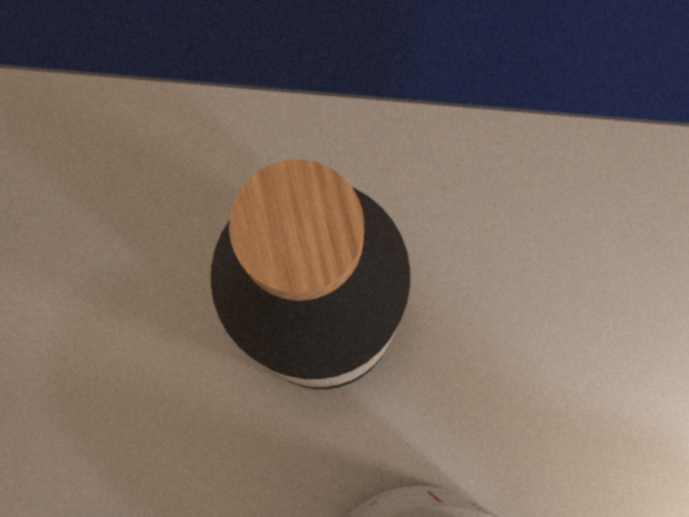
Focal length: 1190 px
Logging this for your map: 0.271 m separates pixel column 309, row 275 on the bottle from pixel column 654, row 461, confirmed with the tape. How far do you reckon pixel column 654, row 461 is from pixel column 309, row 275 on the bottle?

I get 0.271 m.

